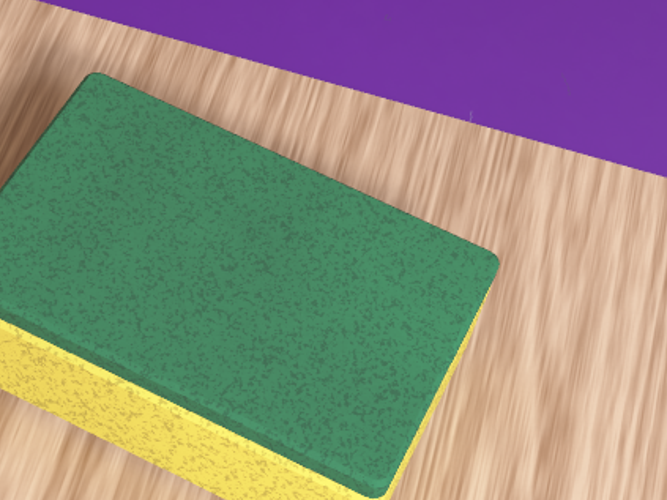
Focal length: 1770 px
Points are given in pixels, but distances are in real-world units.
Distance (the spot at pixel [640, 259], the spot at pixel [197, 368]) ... 12 cm
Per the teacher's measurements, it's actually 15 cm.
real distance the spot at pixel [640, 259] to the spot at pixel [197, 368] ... 15 cm
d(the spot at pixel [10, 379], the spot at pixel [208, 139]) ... 8 cm
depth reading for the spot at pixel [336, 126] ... 51 cm
